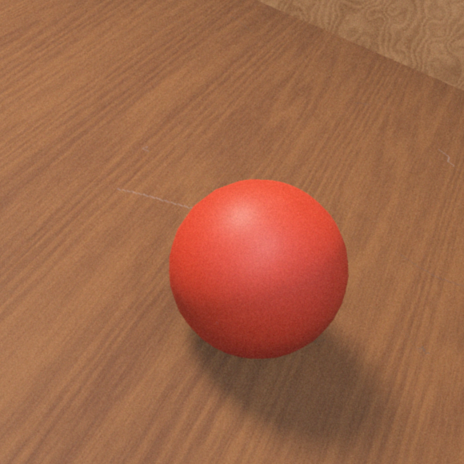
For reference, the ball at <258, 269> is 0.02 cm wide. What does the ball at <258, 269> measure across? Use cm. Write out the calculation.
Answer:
0.02 cm can't be right, so I'll go by the picture.
Depth ≈ 18.9 cm
Edge pixels: (195, 205), (321, 332)
Size in pixels = √((321 - 195)² + (332 - 205)²) = 179 px
Focal length ≈ 820 px
True size = depth · size in pixels / focal length = 18.9 · 179 / 820 = 4.1 cm
